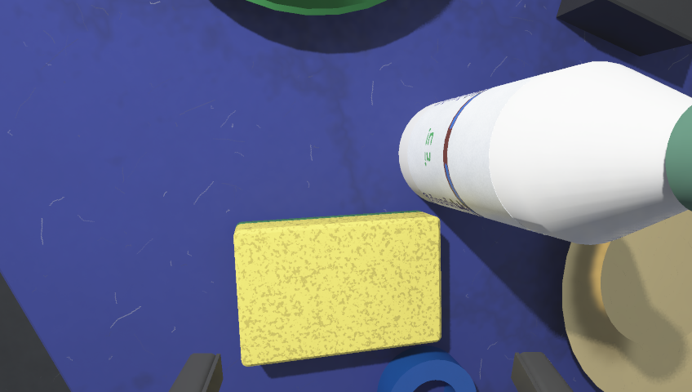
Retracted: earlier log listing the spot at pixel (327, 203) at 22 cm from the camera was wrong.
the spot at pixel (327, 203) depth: 24.8 cm
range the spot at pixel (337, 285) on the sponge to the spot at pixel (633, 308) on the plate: 21.2 cm
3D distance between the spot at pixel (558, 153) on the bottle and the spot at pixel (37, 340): 132.7 cm
